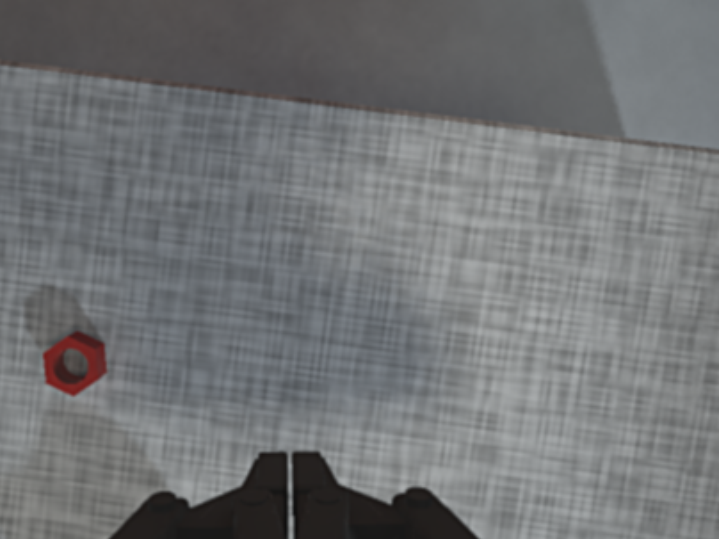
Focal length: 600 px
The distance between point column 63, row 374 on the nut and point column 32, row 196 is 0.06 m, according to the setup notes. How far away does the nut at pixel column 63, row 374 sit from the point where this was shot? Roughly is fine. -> The depth is 0.19 m.
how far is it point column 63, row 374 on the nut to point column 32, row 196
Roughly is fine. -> It comes to 0.06 m.
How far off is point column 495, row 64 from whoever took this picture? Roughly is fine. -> 0.95 m from the camera.
